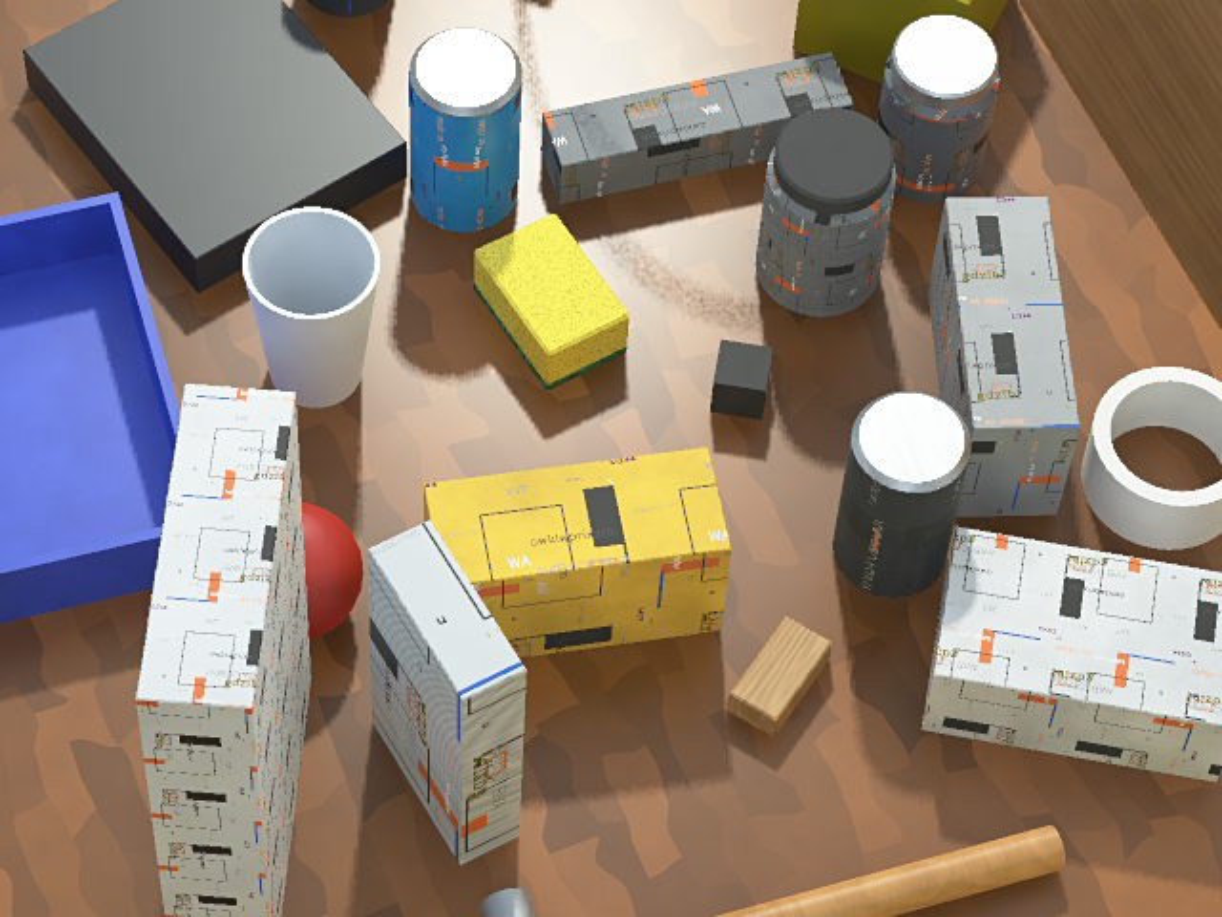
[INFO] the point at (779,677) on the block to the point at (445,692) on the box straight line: 0.8 feet
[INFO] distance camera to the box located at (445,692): 6.3 feet
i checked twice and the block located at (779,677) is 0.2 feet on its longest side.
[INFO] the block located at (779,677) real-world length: 0.2 feet
